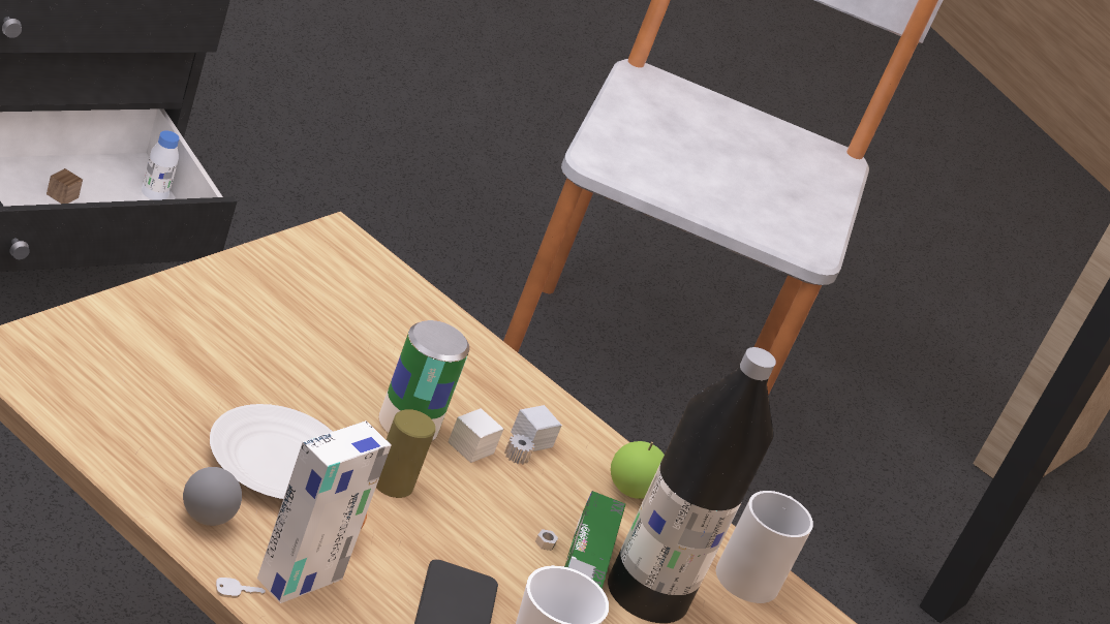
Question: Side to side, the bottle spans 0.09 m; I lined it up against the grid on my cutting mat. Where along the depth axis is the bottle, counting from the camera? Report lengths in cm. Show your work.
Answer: Actual size = 9.0 cm (from the question)
Edges: (660, 463), (740, 503)
Size in the image = sqrt((740 - 660)**2 + (503 - 463)**2) = 89 px
Focal length ~ 2250 px
Distance from the camera = focal length * actual size / size in the image = 2250 * 9.0 / 89 = 227.5 cm
